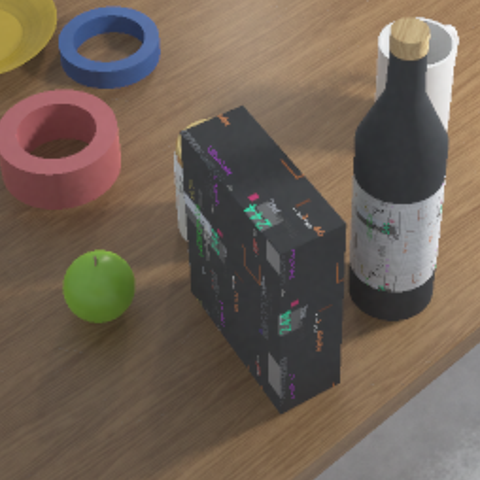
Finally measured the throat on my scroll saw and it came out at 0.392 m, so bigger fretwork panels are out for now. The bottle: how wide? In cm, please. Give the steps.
Distance from the camera ≈ 110.7 cm
Opposite edges: (354, 164), (444, 173)
Size in pixels = √((444 - 354)² + (173 - 164)²) = 90 px
Focal length ≈ 1380 px
Actual size = distance from the camera · size in pixels / focal length = 110.7 · 90 / 1380 = 7.2 cm
